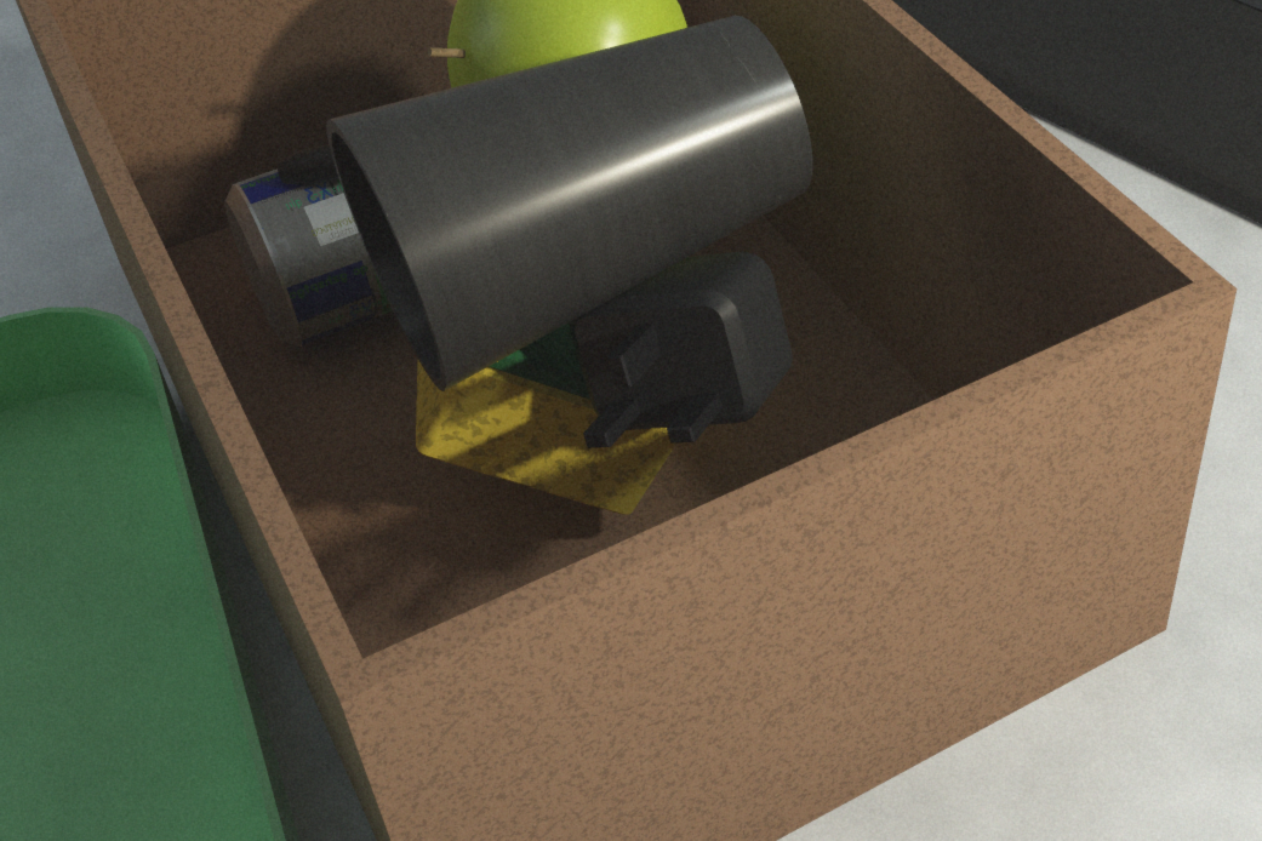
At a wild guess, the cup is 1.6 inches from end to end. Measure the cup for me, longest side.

4.4 inches

